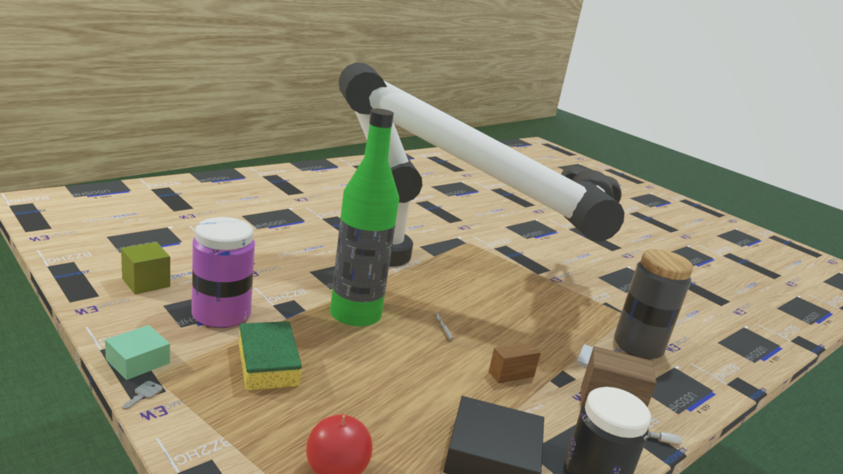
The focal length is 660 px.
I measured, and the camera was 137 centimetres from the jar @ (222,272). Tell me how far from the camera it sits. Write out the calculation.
Depth: about 137.0 cm, as given
No estimate is needed, so the answer is 137.0 cm.
